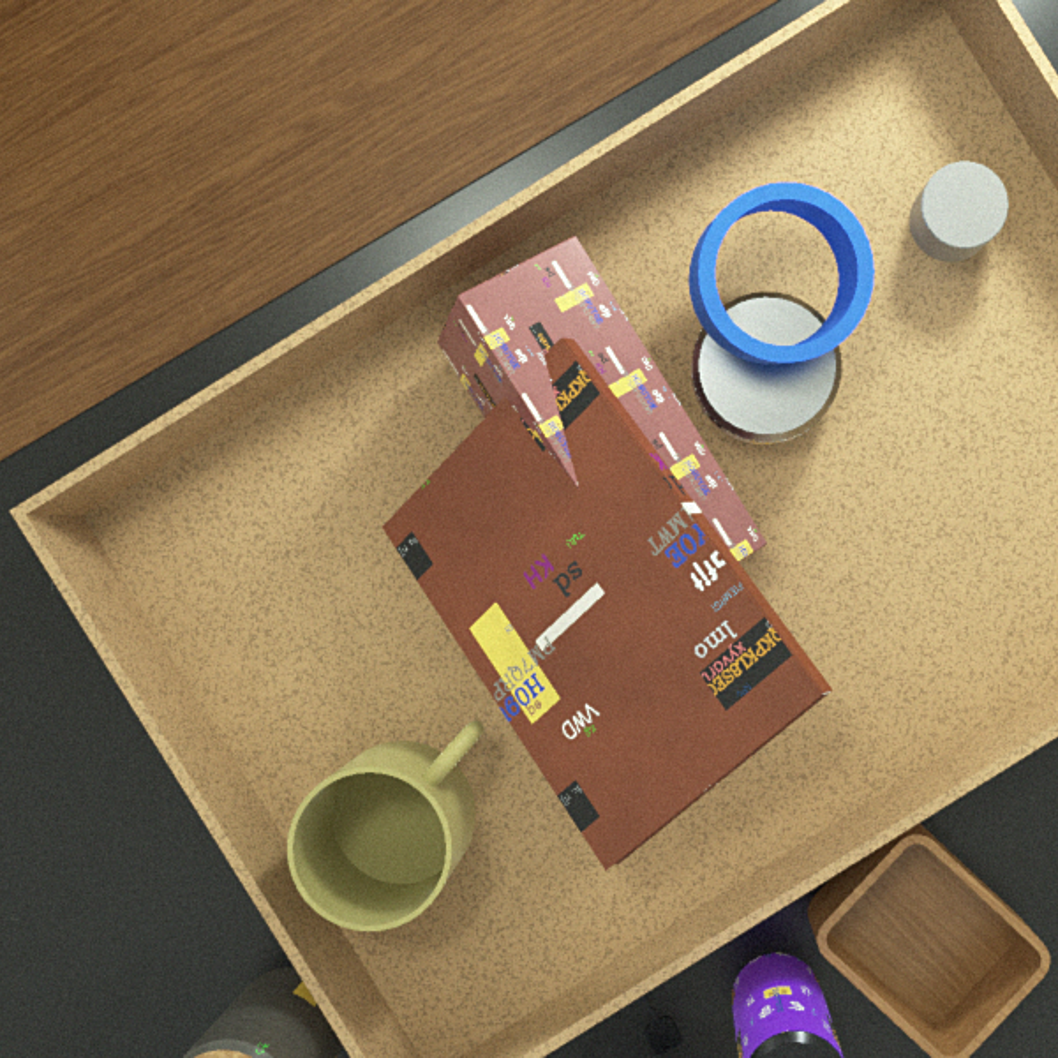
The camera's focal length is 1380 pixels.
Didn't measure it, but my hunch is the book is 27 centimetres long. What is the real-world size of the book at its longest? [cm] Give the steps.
Depth ≈ 71.4 cm
Edge pixels: (467, 438), (719, 780)
Size in pixels = √((719 − 467)² + (780 − 438)²) = 425 px
Real size = depth × size in pixels / focal length = 71.4 × 425 / 1380 = 22.0 cm
